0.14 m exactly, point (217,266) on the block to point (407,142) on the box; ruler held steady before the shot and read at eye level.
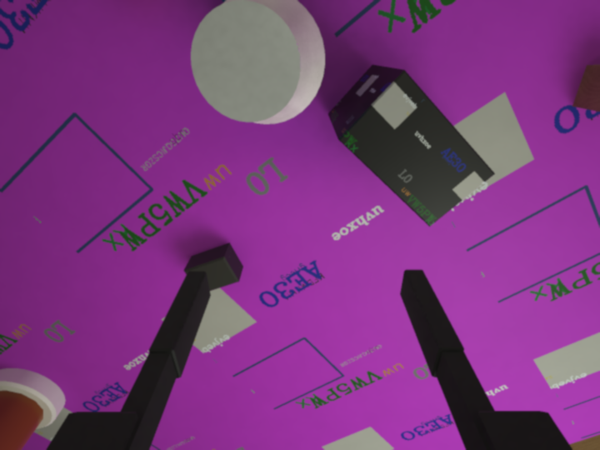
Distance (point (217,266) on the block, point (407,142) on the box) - 0.14 m
